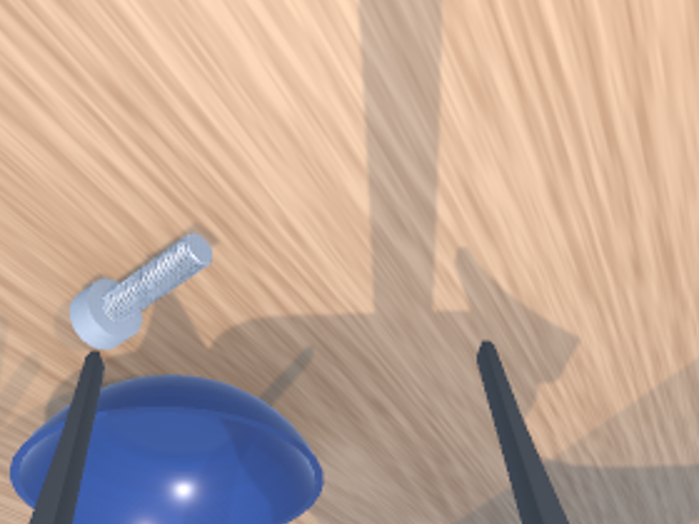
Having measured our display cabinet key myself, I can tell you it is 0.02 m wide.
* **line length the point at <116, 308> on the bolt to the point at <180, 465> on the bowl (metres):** 0.11
